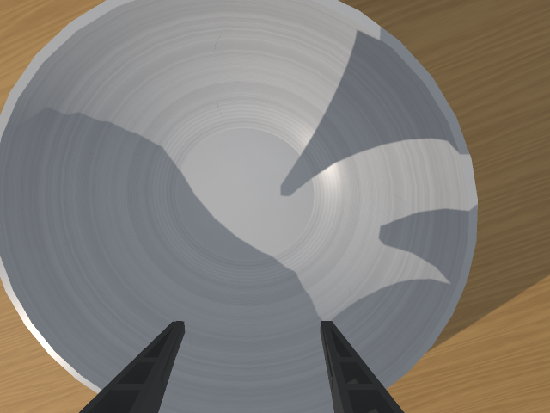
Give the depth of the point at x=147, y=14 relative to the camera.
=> 13.2 centimeters
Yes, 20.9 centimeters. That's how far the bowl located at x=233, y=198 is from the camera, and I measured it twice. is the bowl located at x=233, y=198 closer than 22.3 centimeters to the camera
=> Yes
